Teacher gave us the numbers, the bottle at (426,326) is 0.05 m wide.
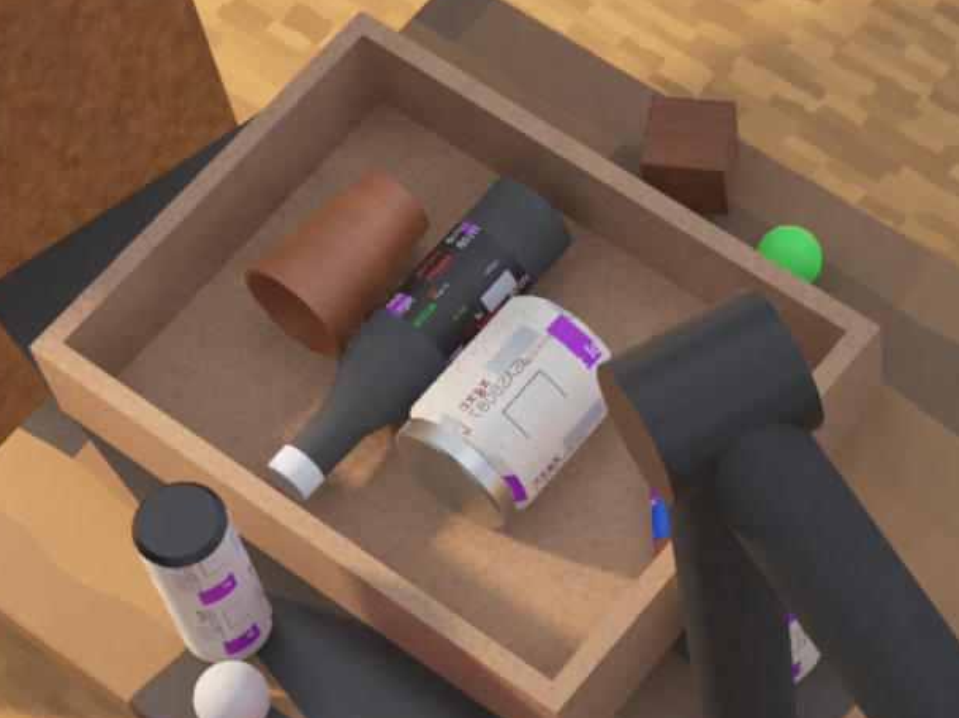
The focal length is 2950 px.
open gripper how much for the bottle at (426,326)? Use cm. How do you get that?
Real span ≈ 5.0 cm (from the question)
No estimate is needed, so the answer is 5.0 cm.
